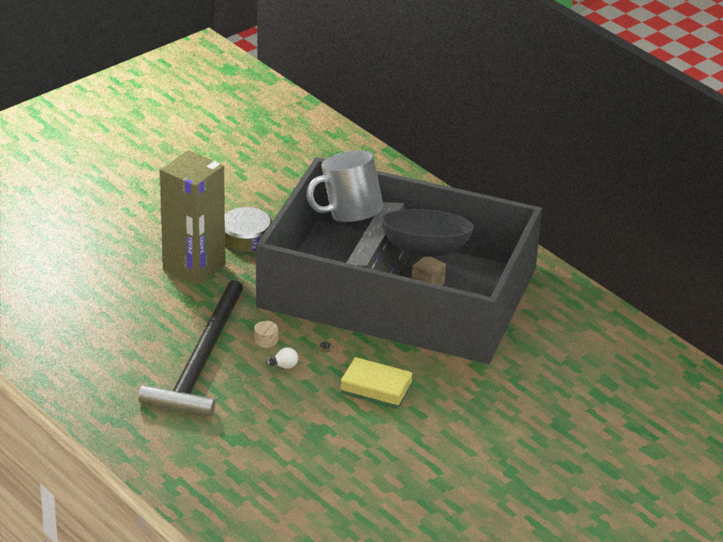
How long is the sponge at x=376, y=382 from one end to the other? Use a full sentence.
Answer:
The true length of the sponge at x=376, y=382, not its pixel size, is 0.3 ft.
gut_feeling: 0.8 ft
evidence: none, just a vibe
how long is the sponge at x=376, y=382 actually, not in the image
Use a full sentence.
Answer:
The true length of the sponge at x=376, y=382, not its pixel size, is 0.3 ft.
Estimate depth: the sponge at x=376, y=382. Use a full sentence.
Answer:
Relative to the camera, the sponge at x=376, y=382 sits at a depth of 10.5 ft.
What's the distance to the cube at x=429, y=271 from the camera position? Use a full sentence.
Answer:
Seen from the camera, the cube at x=429, y=271 lies at a depth of 11.1 ft.
